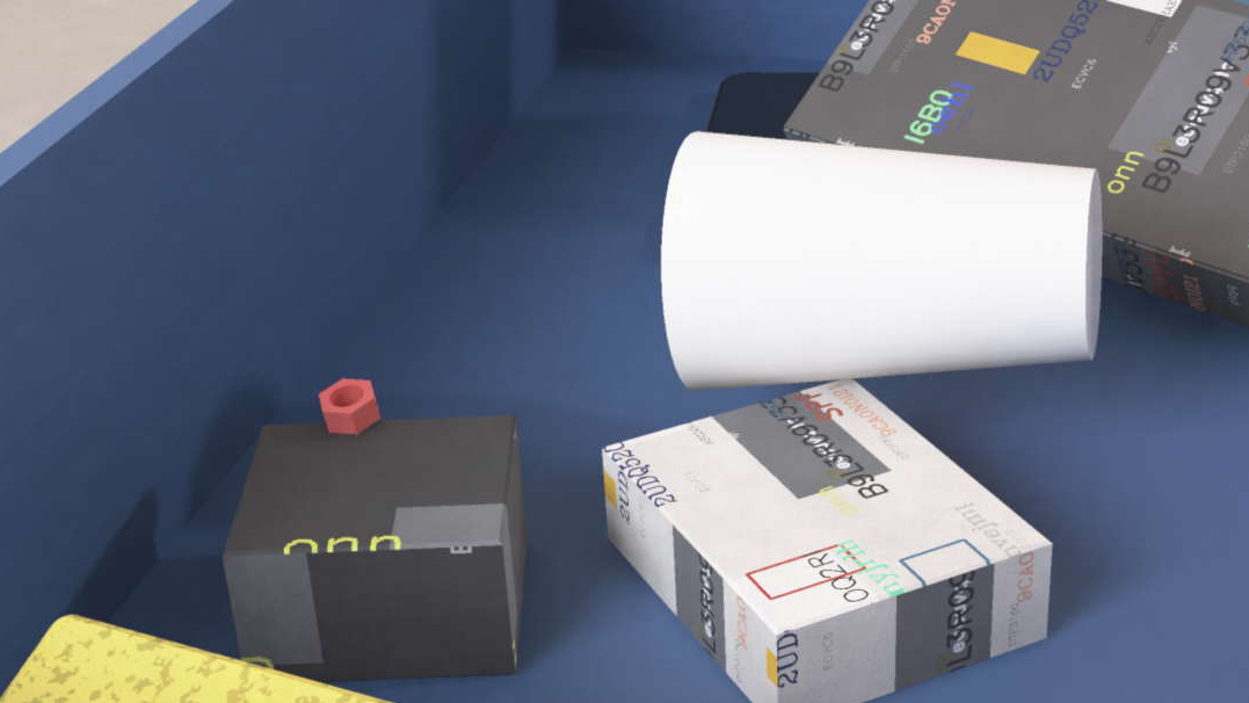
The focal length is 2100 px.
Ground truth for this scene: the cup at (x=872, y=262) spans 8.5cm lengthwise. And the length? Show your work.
True span ≈ 8.5 cm (as stated)
So the length is 8.5 cm.
